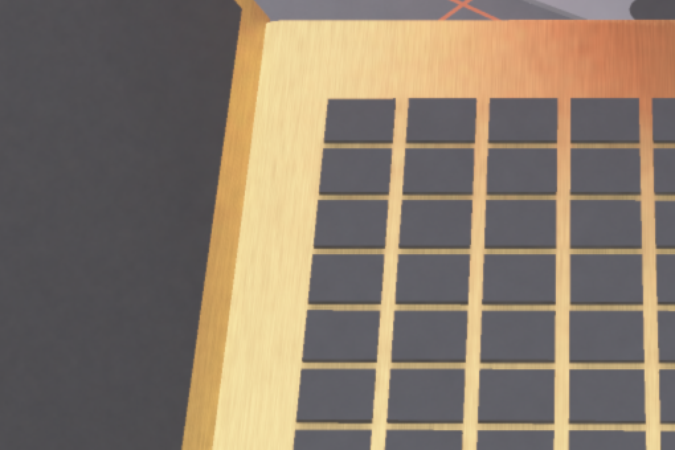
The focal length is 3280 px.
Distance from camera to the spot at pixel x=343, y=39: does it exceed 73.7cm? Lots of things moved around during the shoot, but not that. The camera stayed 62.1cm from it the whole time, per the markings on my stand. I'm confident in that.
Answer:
No
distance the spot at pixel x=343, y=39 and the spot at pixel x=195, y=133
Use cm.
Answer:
5.3cm
